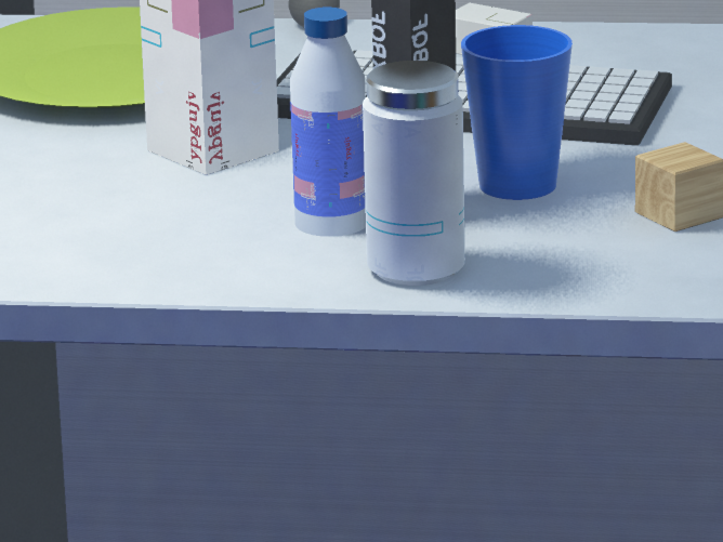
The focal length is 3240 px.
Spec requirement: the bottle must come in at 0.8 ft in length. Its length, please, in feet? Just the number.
0.5
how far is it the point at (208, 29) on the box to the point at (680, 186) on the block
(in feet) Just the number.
1.2
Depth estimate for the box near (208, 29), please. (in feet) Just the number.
7.7
